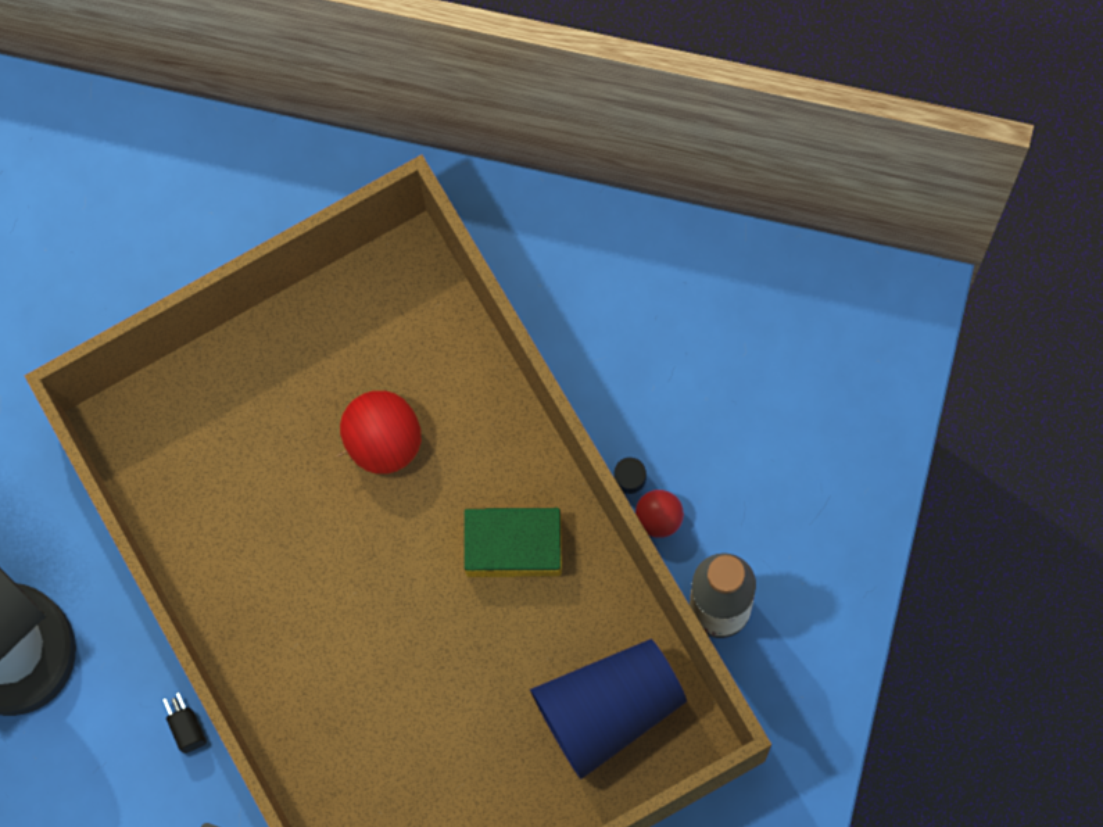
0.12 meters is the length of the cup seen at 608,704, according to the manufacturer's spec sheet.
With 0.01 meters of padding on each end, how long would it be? 0.14 meters
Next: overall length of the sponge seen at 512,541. around 0.09 meters
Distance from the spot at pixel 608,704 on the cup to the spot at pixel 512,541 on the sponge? around 0.18 meters
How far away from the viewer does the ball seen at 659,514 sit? around 2.61 meters
